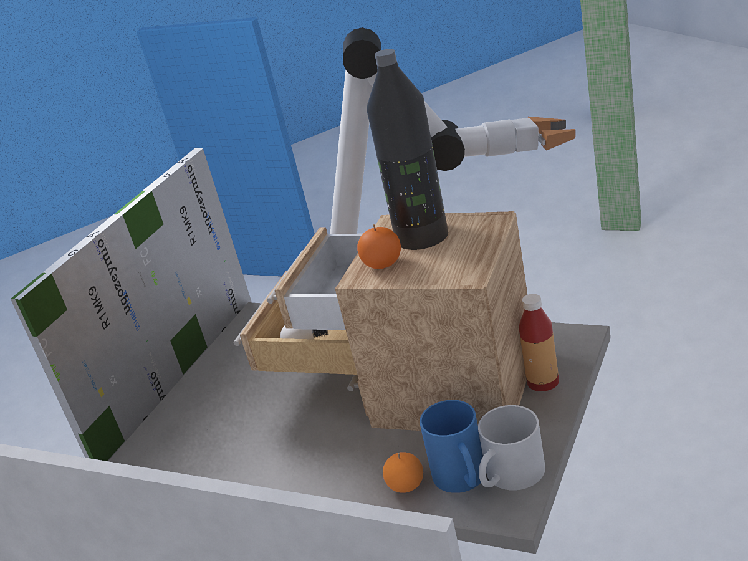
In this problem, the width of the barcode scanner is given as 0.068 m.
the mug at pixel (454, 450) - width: 0.08 m
